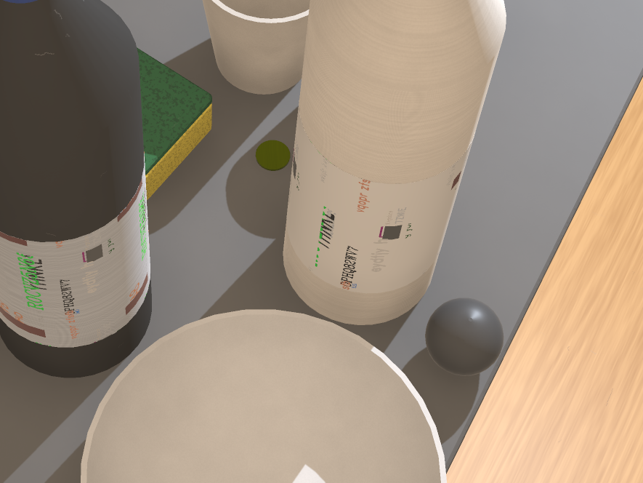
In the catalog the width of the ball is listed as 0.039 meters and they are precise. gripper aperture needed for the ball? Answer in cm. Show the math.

Actual span = 3.9 cm, as given
There's nothing to calculate: the width is 3.9 cm.
